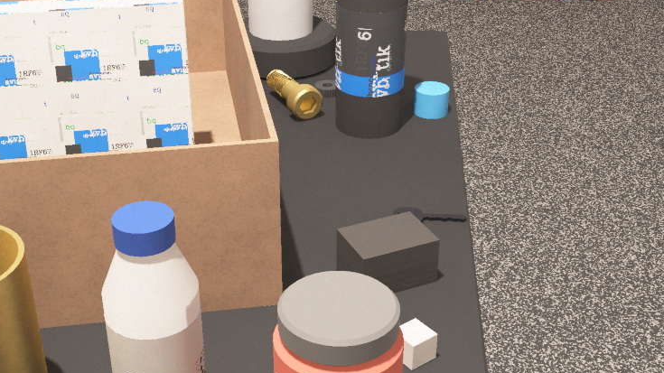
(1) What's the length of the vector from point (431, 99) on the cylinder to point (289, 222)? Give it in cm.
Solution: 21.8
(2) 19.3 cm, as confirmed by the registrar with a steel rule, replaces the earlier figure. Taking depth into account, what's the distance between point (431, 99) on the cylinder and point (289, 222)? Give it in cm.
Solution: 19.3
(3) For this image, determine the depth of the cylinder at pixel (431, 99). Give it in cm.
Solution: 75.2
